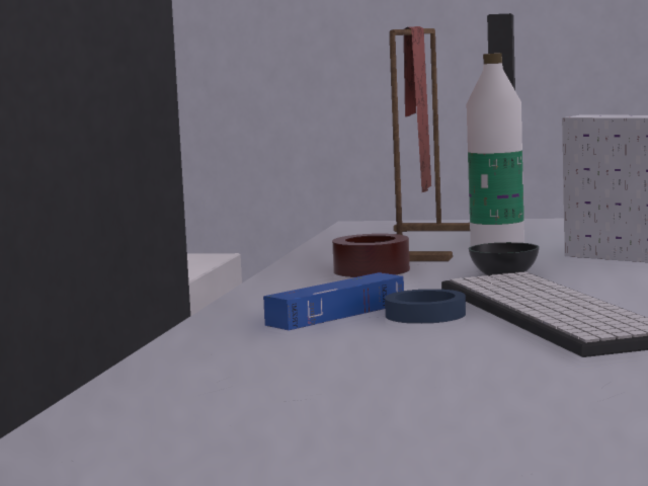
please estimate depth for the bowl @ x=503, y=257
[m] approximately 1.92 metres
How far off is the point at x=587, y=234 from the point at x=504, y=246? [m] approximately 0.15 metres
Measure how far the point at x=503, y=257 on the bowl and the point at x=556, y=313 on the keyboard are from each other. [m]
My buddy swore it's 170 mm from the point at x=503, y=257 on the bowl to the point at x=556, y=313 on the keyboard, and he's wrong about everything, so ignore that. approximately 0.31 metres
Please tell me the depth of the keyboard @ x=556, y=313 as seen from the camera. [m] approximately 1.62 metres
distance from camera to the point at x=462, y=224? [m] approximately 2.43 metres
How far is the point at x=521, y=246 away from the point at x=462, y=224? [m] approximately 0.43 metres
